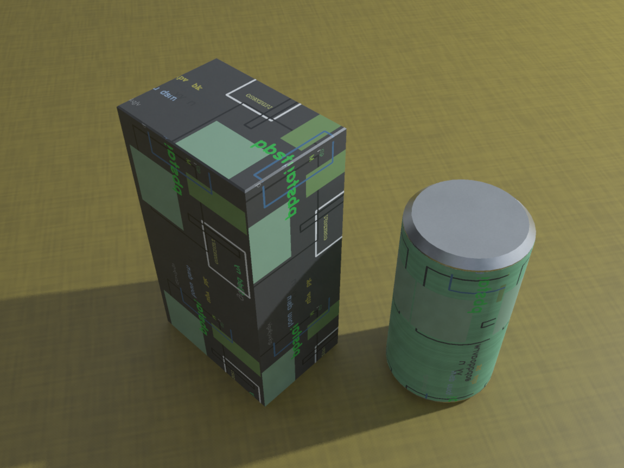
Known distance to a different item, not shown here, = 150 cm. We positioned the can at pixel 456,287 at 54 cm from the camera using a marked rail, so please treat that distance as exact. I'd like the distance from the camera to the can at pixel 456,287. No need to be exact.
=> 54 cm.
